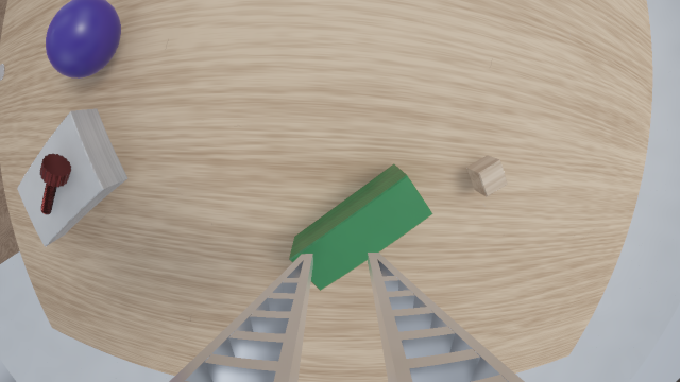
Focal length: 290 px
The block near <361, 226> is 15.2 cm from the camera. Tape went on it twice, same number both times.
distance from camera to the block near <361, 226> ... 15.2 cm.
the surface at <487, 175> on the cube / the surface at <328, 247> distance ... 10.6 cm.
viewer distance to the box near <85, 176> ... 13.8 cm.
